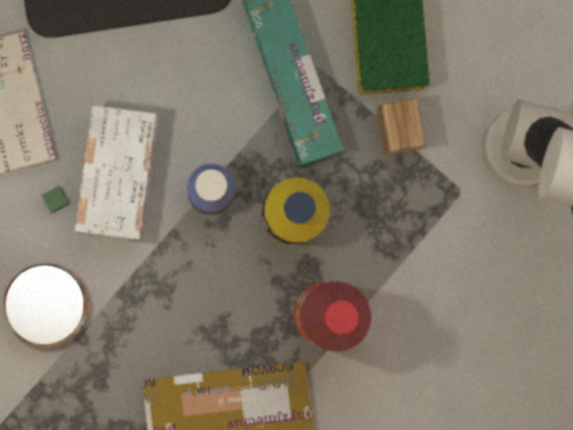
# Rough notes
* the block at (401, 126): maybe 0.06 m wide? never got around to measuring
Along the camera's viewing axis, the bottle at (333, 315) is 1.37 m out.
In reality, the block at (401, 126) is 0.04 m wide.
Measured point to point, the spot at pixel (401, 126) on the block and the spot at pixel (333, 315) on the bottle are 0.24 m apart.
